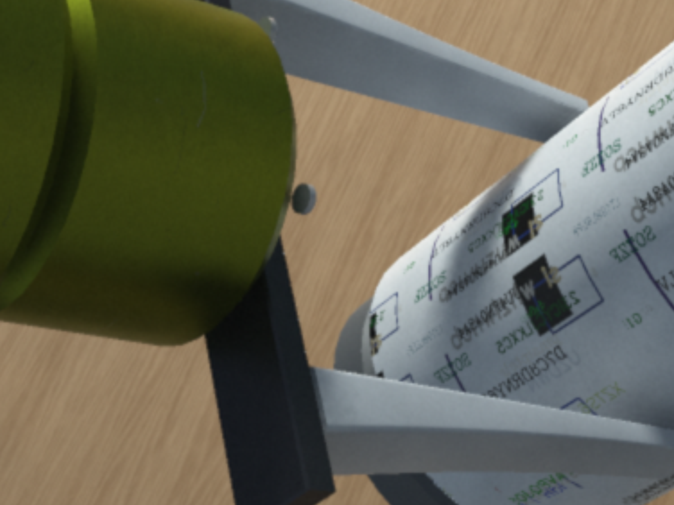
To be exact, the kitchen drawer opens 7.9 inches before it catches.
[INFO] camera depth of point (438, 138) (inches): 58
